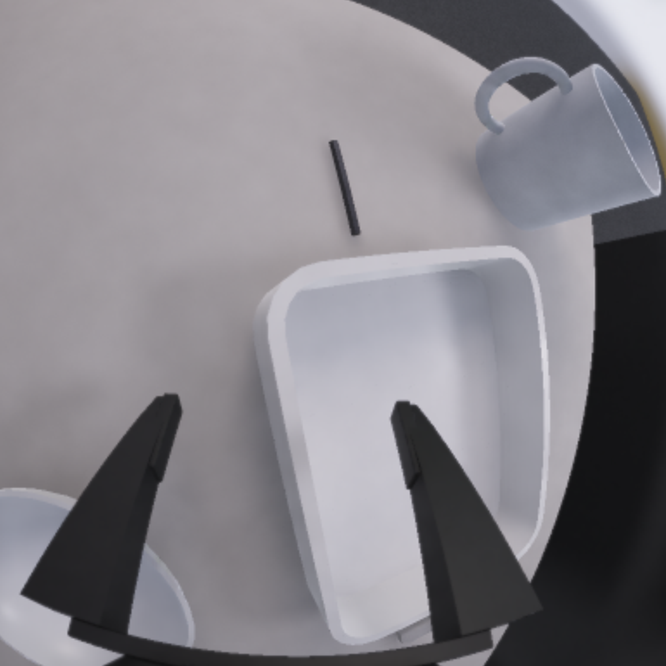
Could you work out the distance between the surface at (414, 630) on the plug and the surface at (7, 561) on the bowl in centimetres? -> 27.8
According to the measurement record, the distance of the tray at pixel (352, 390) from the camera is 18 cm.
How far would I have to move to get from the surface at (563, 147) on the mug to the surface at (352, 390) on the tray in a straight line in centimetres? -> 19.1
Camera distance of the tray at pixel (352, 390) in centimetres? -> 18
